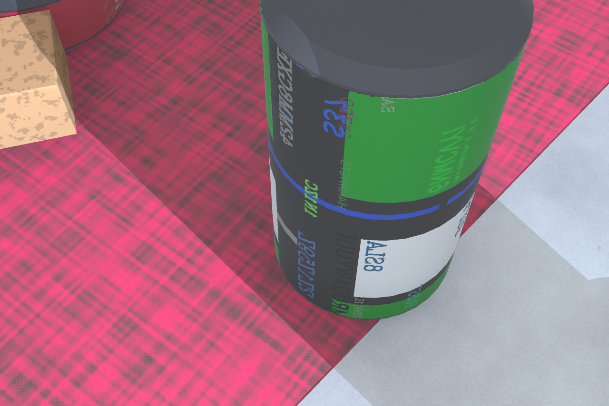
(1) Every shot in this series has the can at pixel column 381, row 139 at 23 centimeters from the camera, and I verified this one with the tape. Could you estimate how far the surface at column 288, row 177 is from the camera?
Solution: 27.7 centimeters.
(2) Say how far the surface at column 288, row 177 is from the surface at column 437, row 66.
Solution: 8.5 centimeters.
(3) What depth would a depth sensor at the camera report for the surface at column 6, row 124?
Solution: 38.9 centimeters.
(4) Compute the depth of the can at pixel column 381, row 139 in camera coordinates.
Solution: 23 centimeters.
